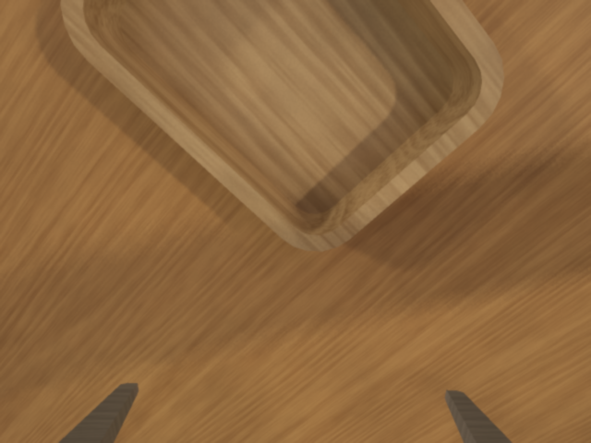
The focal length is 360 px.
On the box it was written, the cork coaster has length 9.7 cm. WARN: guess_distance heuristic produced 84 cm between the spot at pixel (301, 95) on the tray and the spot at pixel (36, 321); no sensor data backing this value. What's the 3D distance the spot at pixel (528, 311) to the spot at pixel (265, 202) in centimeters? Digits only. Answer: 16.5
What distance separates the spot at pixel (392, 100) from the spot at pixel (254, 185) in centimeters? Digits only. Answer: 7.4
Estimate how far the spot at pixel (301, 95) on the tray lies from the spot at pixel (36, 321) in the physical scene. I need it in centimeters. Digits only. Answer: 20.4
